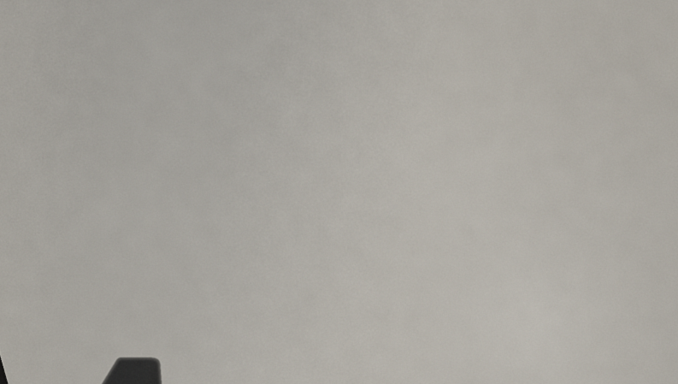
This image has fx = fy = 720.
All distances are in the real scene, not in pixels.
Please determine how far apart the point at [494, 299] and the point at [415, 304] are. 2.9 centimeters
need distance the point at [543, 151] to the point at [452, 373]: 9.5 centimeters
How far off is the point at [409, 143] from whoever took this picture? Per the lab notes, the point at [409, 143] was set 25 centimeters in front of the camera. 25 centimeters
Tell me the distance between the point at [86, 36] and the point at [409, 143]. 13 centimeters
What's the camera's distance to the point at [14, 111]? 29.5 centimeters
